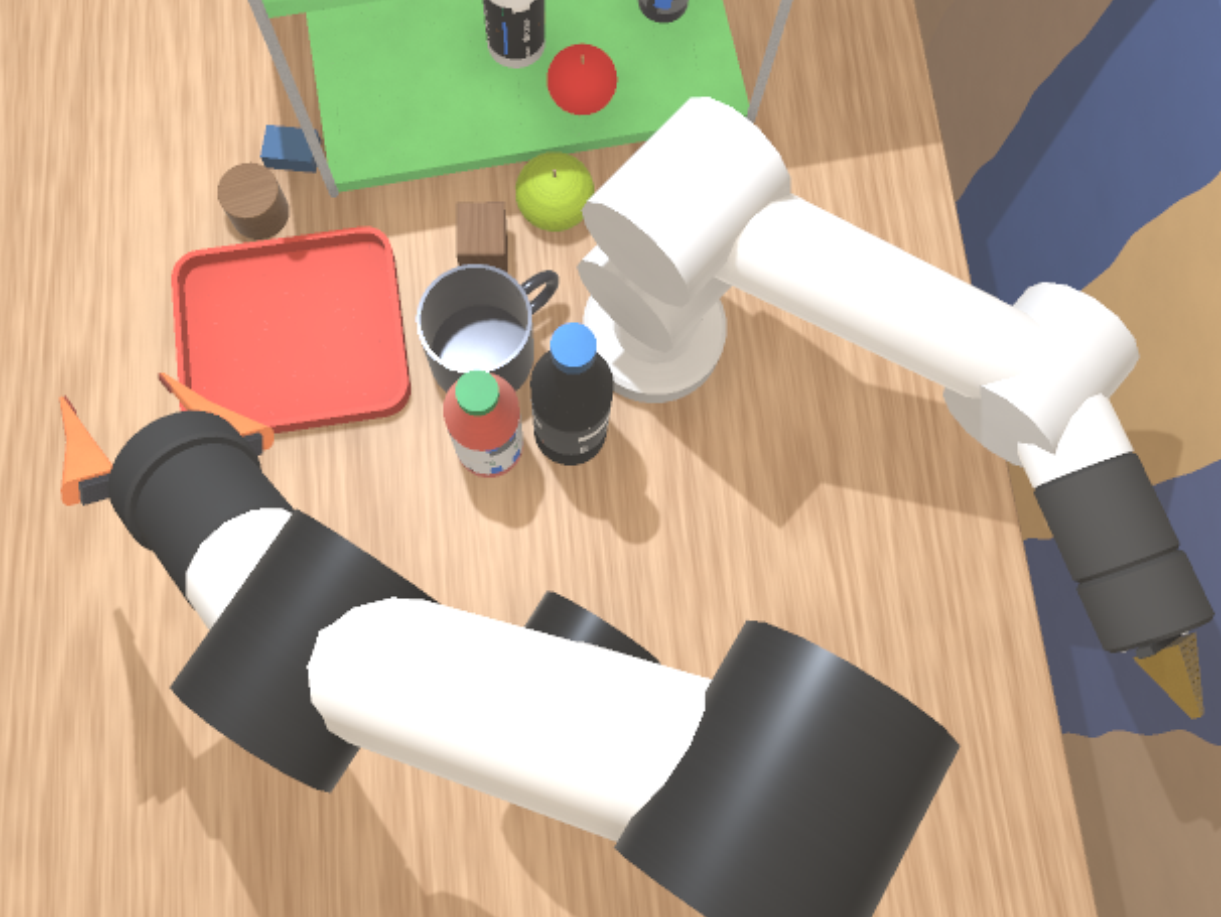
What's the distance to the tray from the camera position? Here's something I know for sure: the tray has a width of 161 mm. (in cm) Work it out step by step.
Actual size = 16.1 cm (your figure)
Edges: (176, 349), (401, 318)
Size in the image = √((401 - 176)² + (349 - 318)²) = 227 px
Focal length ≈ 1250 px
Depth = focal length · actual size / size in the image = 1250 · 16.1 / 227 = 88.7 cm
